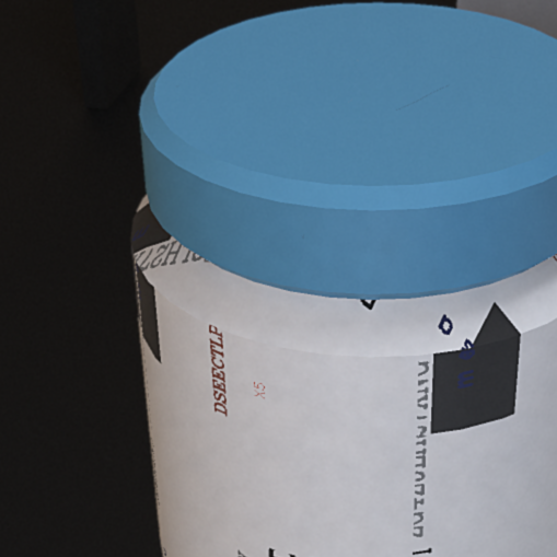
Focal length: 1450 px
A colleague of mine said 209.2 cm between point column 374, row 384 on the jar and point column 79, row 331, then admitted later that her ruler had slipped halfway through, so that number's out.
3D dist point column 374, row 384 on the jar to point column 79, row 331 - 169.8 cm
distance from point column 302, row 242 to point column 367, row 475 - 3.2 cm
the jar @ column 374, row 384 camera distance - 17.1 cm
